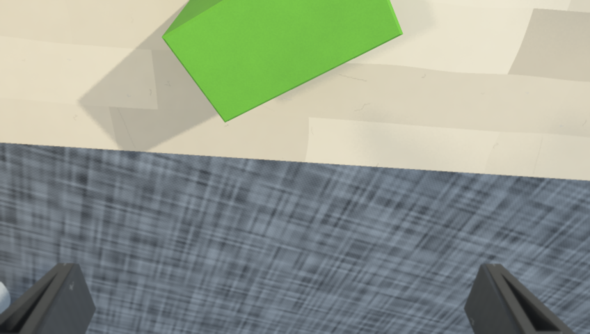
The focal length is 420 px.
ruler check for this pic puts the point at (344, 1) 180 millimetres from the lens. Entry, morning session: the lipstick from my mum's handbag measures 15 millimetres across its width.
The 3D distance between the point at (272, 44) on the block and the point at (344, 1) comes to 37 millimetres.
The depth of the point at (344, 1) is 180 millimetres.
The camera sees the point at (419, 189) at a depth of 330 millimetres.
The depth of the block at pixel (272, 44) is 191 millimetres.
